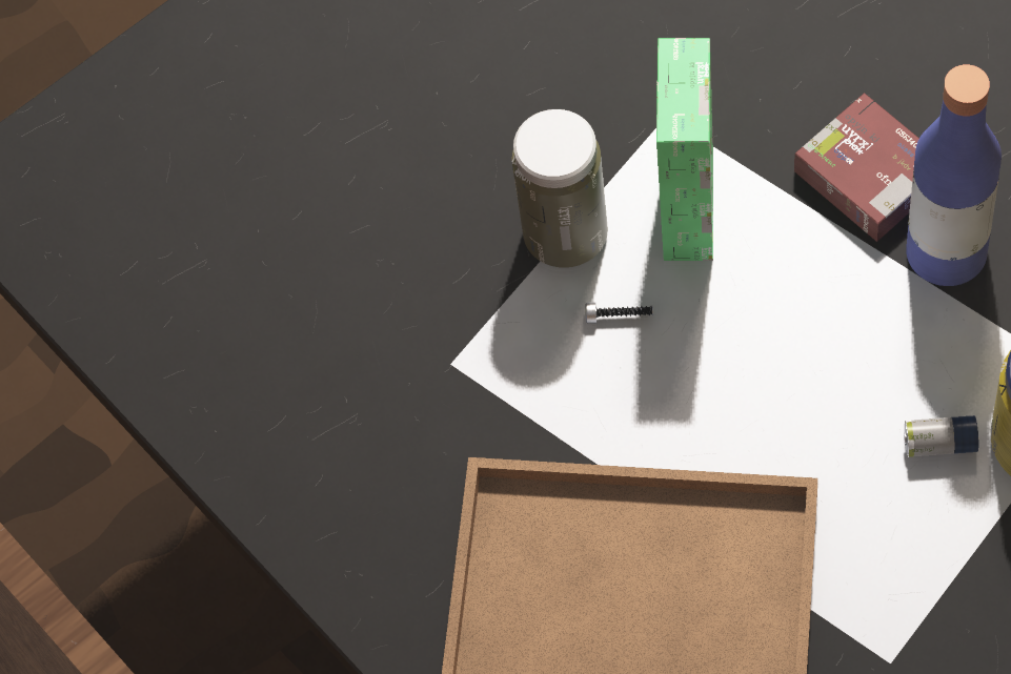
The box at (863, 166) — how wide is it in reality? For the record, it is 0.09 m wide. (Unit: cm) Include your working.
Physical size = 9.0 cm (as stated)
So the width is 9.0 cm.
